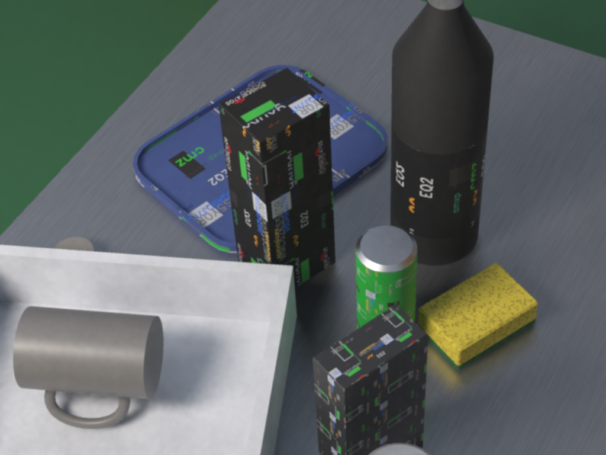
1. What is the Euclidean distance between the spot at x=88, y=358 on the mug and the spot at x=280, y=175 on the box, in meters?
0.229 meters
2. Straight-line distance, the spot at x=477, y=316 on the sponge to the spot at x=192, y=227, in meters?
0.31 meters
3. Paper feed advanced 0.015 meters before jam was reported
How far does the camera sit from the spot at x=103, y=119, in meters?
2.369 meters
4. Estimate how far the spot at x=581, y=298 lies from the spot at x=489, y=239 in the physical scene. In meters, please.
0.111 meters
